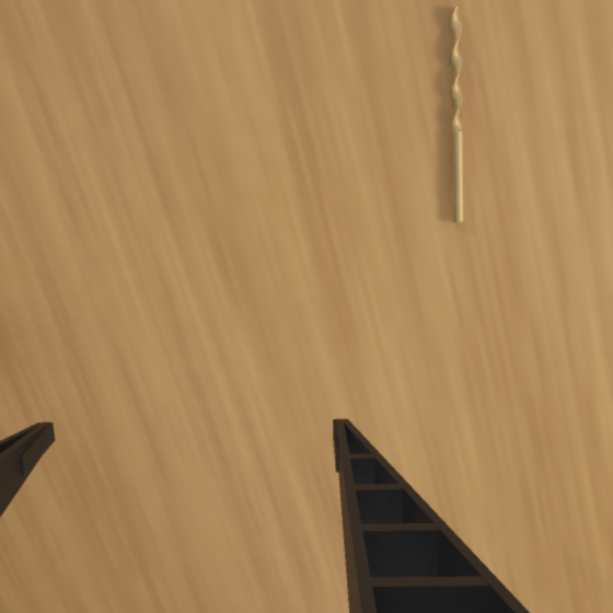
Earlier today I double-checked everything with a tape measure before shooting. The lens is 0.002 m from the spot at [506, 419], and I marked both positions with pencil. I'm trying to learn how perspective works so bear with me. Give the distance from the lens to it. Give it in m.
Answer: I think there's been a mix-up: it looks like 0.213 m, not 0.002 m.
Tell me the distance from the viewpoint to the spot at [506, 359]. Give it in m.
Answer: 0.207 m or so.
